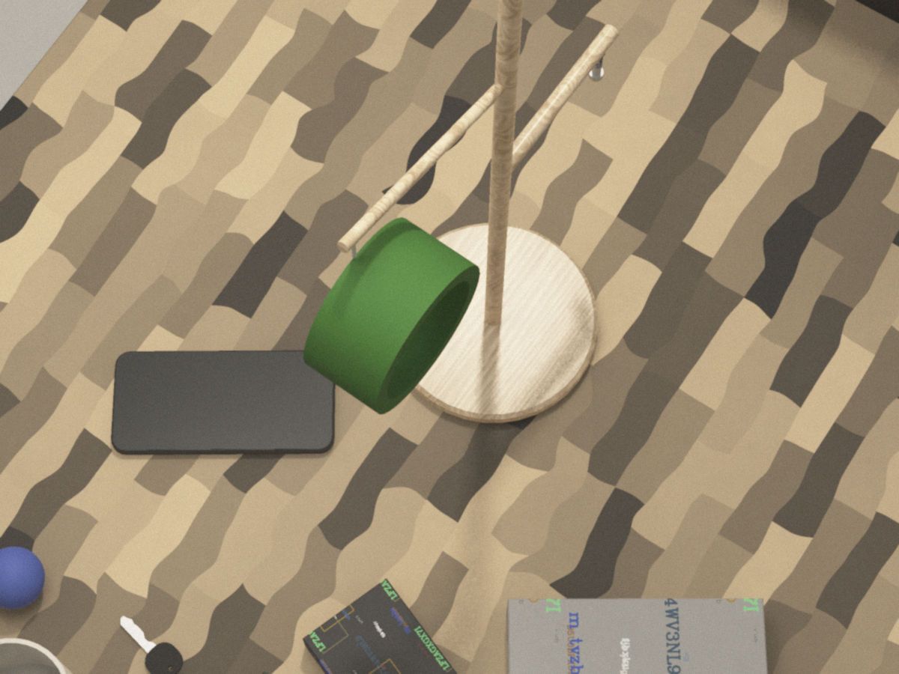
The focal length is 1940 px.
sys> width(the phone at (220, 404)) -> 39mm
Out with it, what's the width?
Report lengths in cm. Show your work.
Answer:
Physical size = 3.9 cm, as given
There's nothing to calculate: the width is 3.9 cm.
